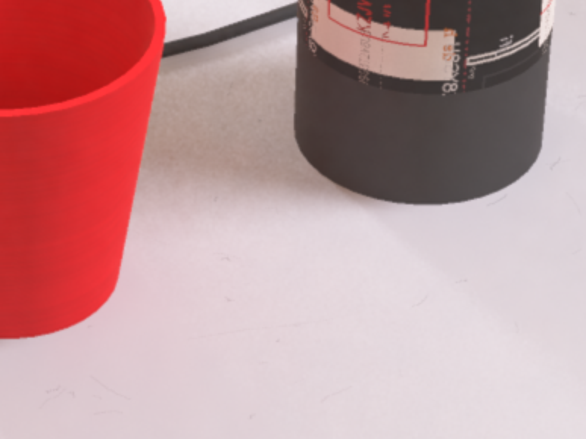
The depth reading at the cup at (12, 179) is 34.5 inches.
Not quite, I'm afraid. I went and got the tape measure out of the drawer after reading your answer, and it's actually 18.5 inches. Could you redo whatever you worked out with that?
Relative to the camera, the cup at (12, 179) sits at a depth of 18.5 inches.
